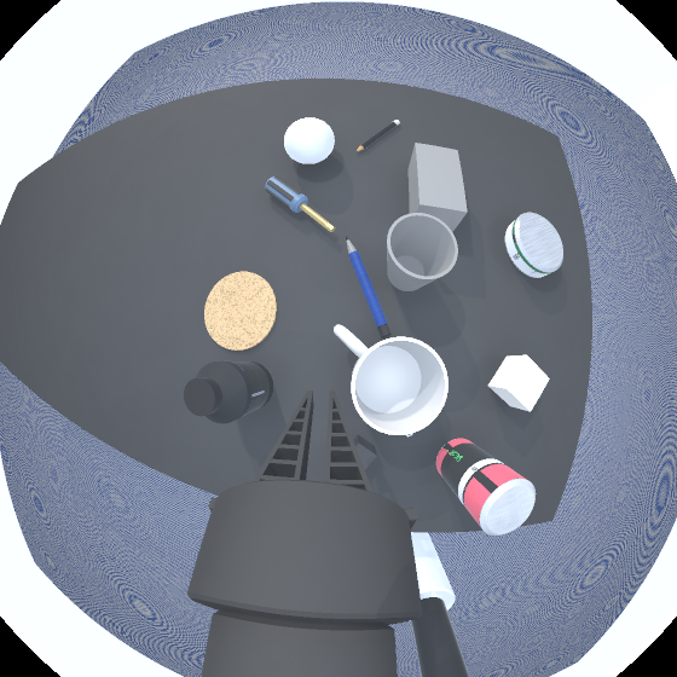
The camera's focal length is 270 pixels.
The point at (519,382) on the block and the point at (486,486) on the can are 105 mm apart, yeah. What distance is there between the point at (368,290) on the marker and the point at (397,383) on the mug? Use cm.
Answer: 8.8 cm.
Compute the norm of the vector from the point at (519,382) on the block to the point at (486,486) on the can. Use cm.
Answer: 10.5 cm.
